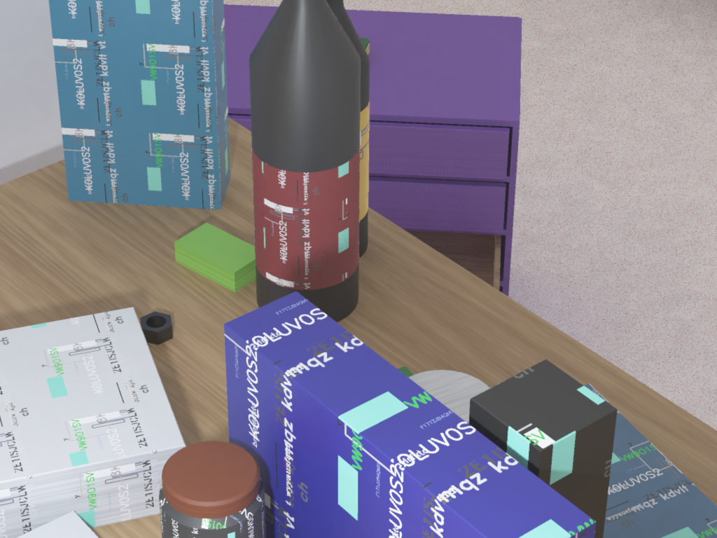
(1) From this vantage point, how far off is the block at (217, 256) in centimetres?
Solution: About 162.5 cm from the camera.
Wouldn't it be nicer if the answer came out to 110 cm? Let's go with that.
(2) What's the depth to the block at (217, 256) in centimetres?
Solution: Roughly 162.5 cm from the viewpoint.
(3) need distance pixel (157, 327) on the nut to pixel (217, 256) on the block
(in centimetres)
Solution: I'd say 9.2 cm.
